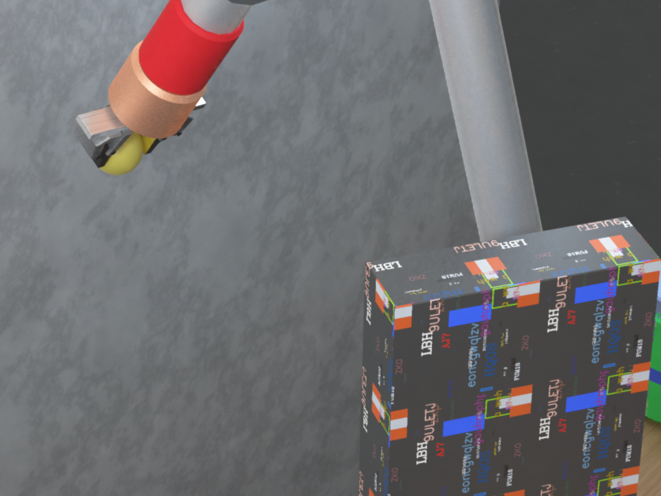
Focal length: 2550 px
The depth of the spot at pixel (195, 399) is 7.9 feet.
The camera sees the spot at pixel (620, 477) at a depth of 6.2 feet.
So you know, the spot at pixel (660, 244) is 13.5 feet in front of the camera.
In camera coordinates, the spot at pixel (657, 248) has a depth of 13.5 feet.
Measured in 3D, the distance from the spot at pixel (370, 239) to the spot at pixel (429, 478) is 2.7 feet.
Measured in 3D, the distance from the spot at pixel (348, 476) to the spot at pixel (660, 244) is 4.5 feet.
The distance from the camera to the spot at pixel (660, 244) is 13.5 feet.
